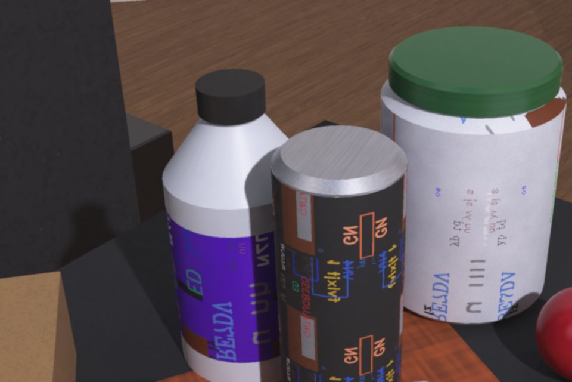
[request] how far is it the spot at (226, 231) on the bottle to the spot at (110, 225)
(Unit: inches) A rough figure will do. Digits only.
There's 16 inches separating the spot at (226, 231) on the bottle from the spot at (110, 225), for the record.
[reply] 16
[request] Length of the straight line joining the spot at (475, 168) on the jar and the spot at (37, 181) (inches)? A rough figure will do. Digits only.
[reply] 15
